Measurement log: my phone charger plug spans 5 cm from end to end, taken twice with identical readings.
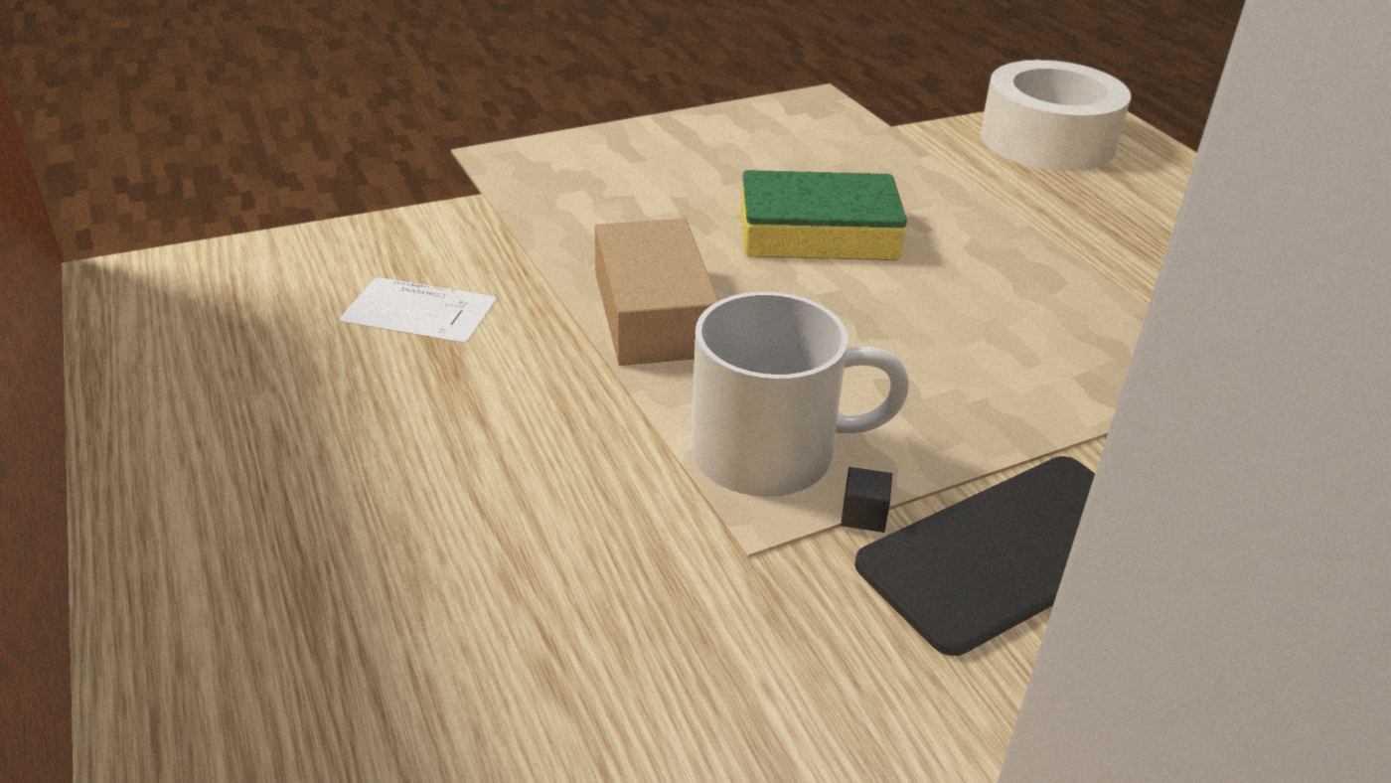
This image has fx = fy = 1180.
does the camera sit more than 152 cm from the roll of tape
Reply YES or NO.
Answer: NO
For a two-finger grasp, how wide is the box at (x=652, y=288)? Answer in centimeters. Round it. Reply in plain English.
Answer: Somewhere near 7 cm.
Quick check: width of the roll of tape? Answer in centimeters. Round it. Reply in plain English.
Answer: Looks like 11 cm.
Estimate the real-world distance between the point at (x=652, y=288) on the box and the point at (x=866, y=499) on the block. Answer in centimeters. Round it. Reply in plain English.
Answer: Estimated: 20 cm.
